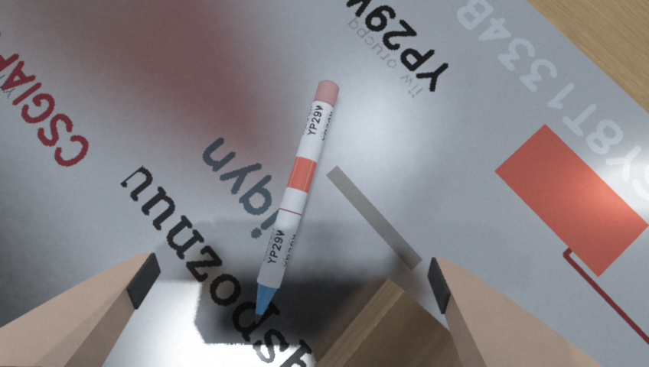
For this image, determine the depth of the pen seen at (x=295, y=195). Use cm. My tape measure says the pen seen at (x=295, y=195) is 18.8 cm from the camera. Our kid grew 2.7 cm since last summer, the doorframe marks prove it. I'll go with the given 18.8 cm.
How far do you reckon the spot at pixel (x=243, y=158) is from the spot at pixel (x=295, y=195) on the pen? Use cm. Straight line: 4.6 cm.
